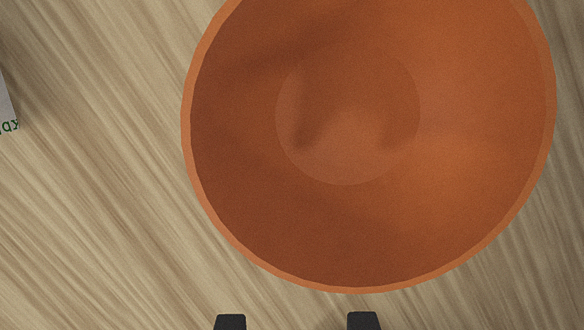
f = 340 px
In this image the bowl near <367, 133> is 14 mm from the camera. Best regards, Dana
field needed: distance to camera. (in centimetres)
14 mm can't be right. It looks like about 14.2 cm.
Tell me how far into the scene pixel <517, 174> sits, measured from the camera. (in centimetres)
About 10.9 cm.
